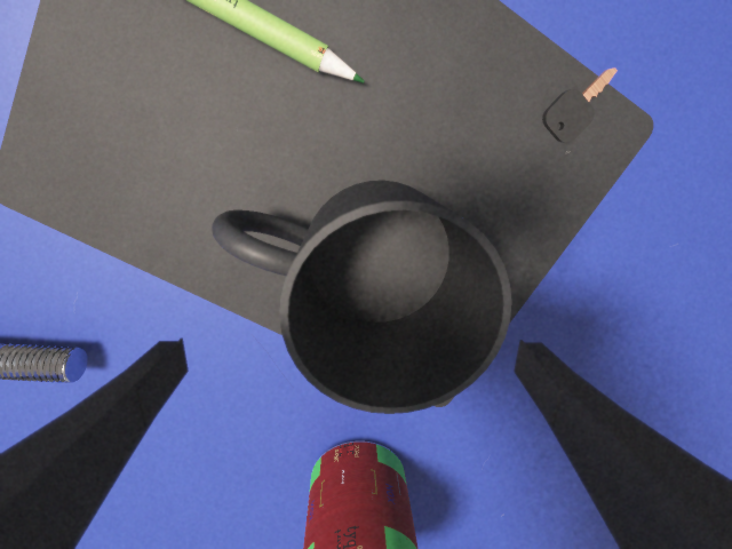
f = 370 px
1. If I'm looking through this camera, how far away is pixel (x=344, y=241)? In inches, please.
8.2 inches
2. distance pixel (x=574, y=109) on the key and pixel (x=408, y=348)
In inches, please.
5.9 inches
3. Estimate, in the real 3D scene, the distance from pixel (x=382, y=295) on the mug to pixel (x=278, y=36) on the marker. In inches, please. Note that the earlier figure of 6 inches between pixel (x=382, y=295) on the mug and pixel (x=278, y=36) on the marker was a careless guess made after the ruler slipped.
5.5 inches
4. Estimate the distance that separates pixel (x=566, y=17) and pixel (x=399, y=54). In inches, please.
3.3 inches
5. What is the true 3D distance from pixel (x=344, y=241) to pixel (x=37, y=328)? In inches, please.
7.4 inches
